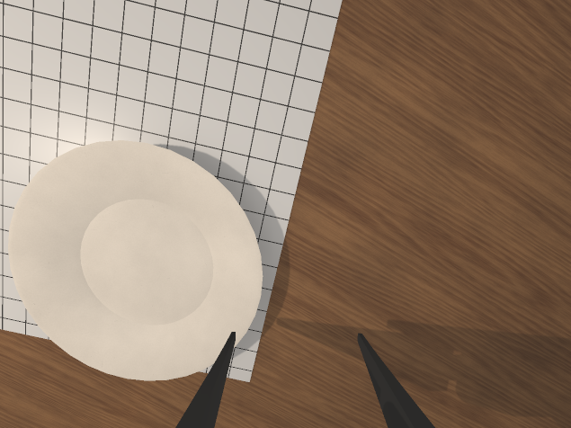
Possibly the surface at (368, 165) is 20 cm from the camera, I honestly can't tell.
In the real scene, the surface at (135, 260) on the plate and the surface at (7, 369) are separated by 16.1 cm, point to point.
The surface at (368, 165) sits 15.9 cm from the camera.
